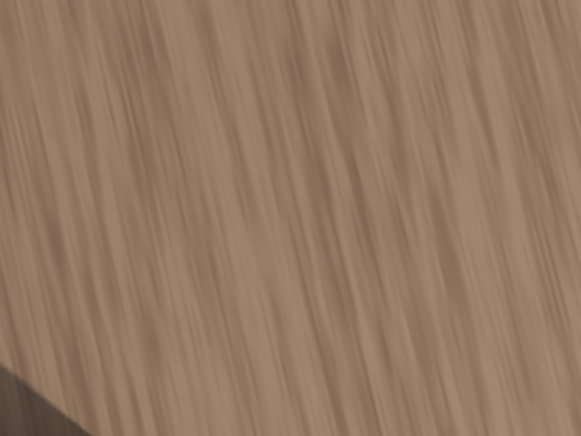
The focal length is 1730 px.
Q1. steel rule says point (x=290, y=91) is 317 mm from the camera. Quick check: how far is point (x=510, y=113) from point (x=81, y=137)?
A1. Around 78 mm.

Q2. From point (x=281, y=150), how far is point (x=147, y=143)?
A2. Around 24 mm.

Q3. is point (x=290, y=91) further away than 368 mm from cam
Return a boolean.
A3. False

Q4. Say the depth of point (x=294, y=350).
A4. Around 310 mm.

